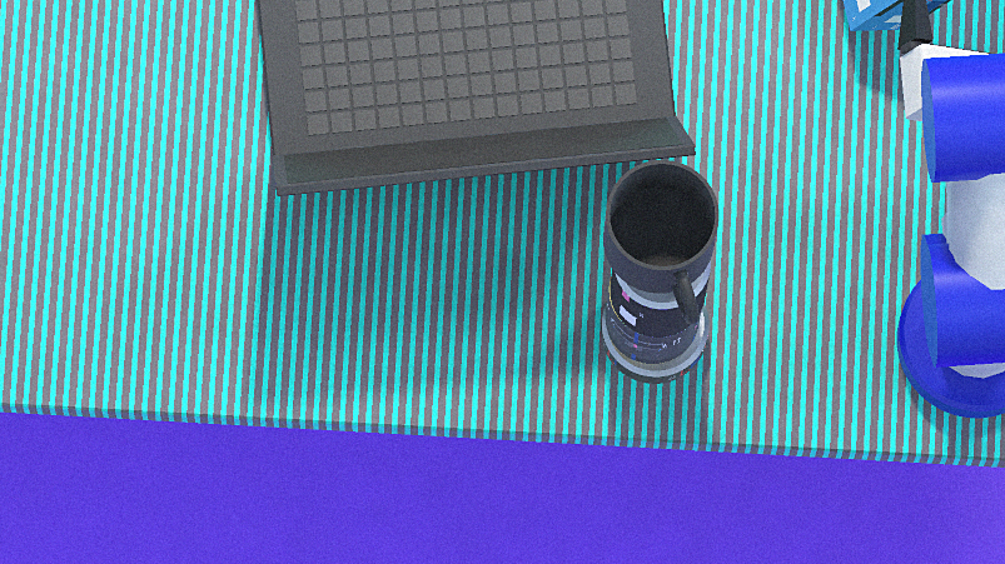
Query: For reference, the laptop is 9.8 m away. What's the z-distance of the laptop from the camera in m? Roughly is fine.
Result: 9.8 m
